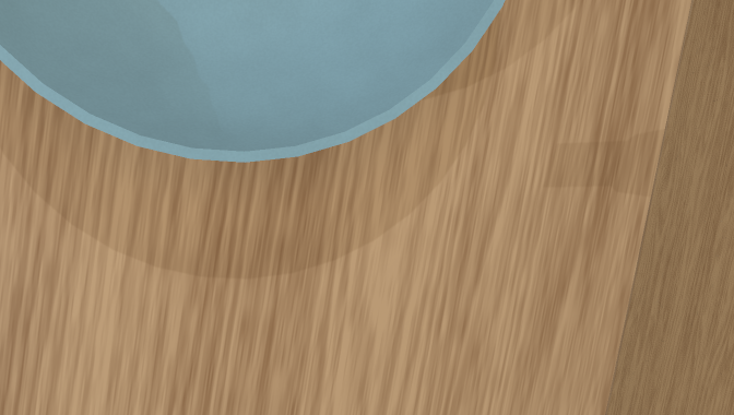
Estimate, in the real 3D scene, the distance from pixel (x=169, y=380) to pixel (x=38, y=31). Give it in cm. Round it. 12 cm.
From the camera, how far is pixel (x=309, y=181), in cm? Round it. 24 cm.
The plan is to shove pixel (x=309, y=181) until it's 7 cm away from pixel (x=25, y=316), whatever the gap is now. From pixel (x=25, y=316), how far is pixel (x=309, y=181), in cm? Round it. 10 cm.
